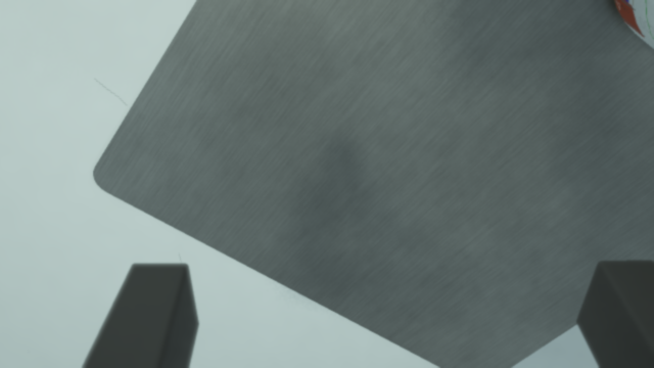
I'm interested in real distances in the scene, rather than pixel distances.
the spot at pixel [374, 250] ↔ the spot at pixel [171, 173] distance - 10 cm
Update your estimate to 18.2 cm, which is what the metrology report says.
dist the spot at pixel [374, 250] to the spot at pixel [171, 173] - 18.2 cm
